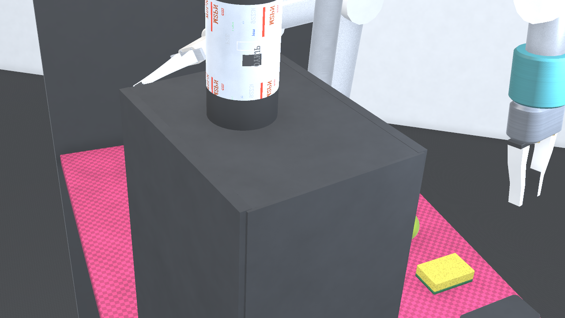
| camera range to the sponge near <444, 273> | 1.35 meters |
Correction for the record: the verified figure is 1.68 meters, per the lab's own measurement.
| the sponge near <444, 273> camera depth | 1.68 meters |
